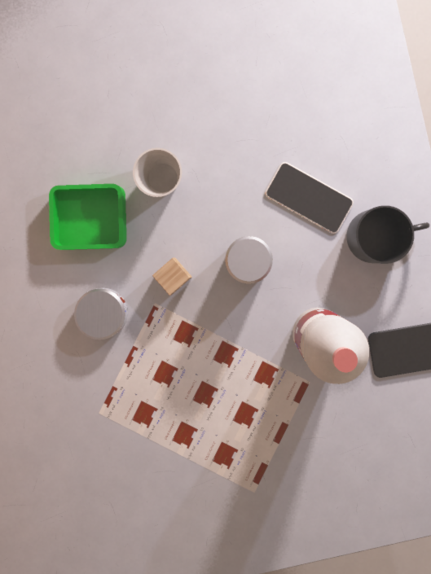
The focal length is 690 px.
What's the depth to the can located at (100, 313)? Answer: 115.4 cm.
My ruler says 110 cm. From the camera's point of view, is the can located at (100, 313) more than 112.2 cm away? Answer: No.
